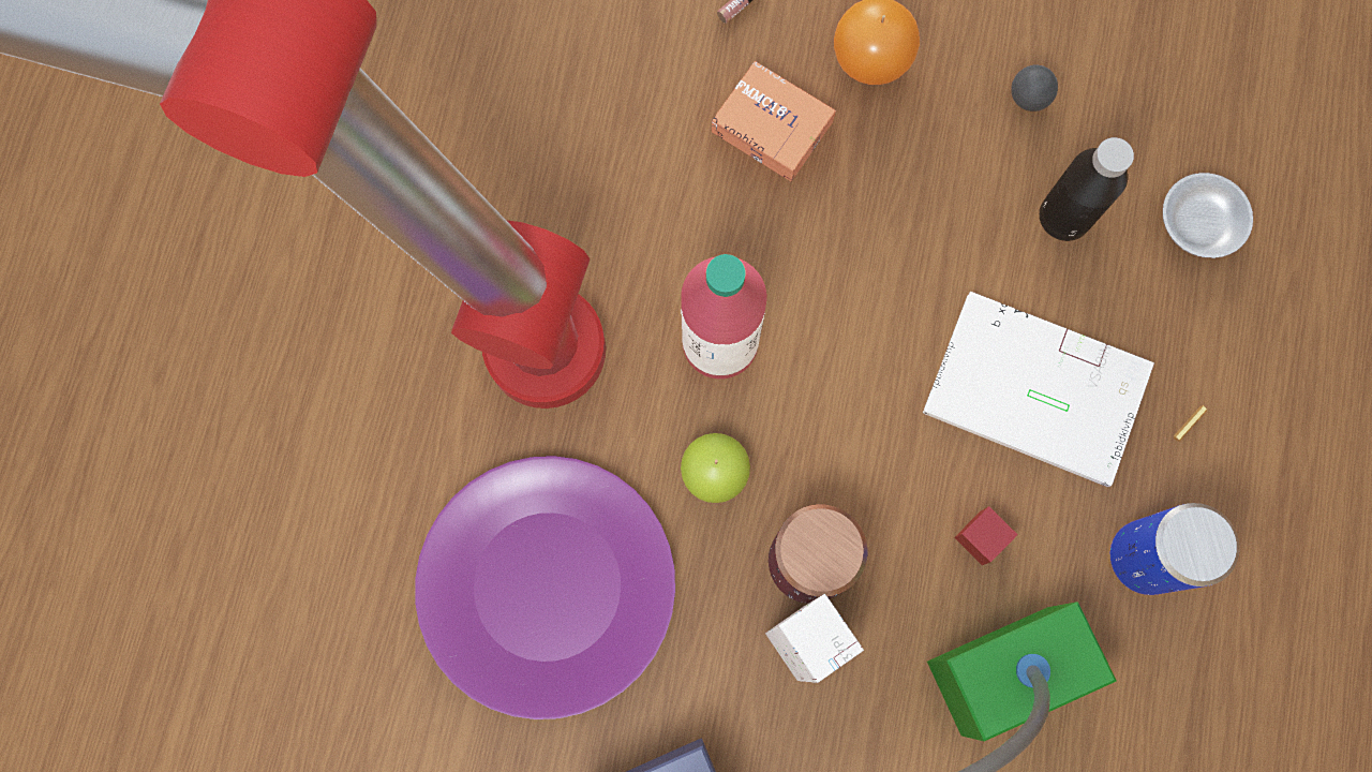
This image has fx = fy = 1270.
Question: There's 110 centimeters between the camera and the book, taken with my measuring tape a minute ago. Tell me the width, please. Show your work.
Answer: Depth ≈ 110.0 cm (your figure)
Endpoints: (1016, 450), (1063, 328)
Size in the image = sqrt((1063 - 1016)^2 + (450 - 328)^2) = 131 px
True size = depth * size in the image / focal length = 110.0 * 131 / 1270 = 11.3 cm
